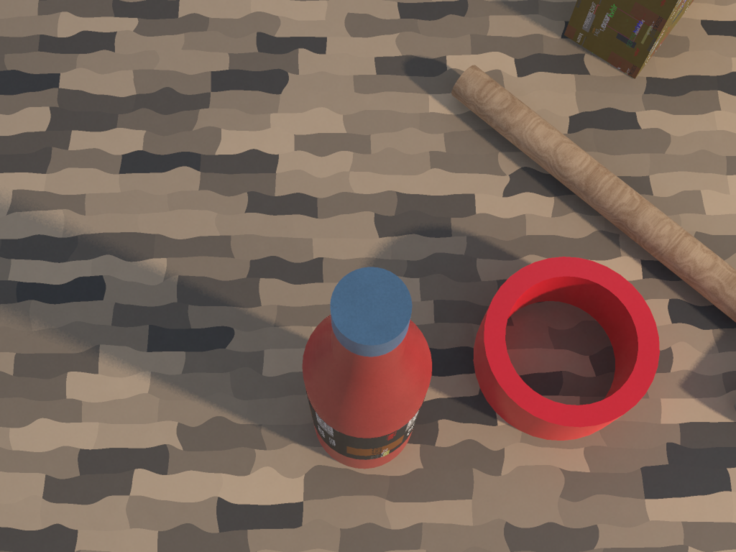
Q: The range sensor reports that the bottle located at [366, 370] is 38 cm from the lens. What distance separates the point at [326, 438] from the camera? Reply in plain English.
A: Along the camera's viewing axis, the point at [326, 438] is 50.3 cm out.
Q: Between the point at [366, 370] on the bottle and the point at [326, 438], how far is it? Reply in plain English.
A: The Euclidean distance from the point at [366, 370] on the bottle to the point at [326, 438] measures 13.4 cm.
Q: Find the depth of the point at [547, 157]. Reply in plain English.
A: The z-distance from the camera to the point at [547, 157] is 61.3 cm.
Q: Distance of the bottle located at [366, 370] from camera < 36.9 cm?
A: No
